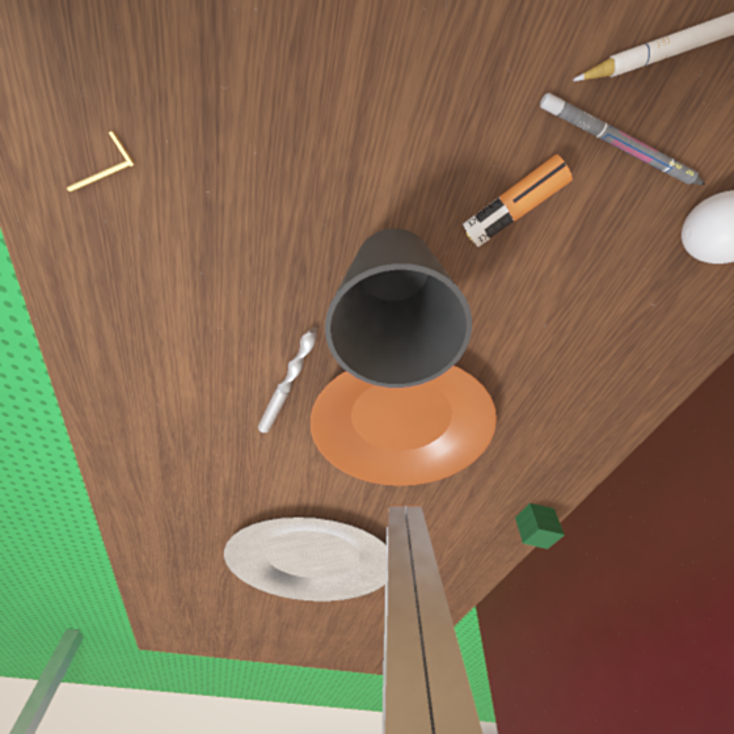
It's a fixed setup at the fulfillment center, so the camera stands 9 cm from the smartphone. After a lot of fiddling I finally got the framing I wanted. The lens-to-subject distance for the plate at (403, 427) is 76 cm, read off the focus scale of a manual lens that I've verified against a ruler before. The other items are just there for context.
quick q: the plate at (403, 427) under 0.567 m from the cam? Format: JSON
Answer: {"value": false}
